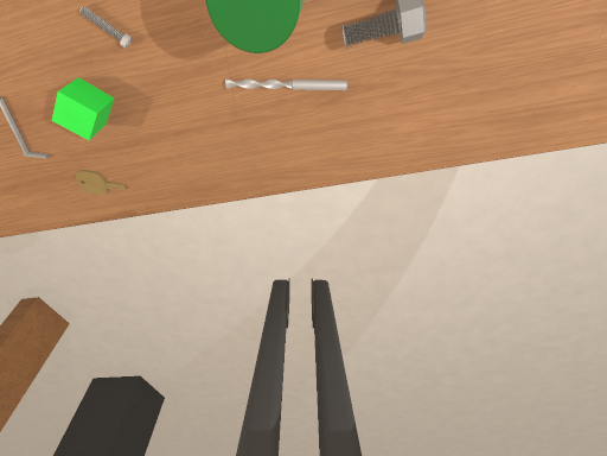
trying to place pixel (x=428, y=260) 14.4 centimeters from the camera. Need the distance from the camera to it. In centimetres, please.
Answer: Maybe 129.2 centimeters.
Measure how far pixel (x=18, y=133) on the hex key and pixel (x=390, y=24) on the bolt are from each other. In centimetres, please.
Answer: They're about 32.9 centimeters apart.
